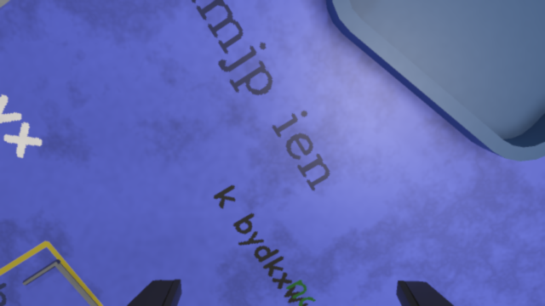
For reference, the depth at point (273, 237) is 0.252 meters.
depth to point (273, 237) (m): 0.252
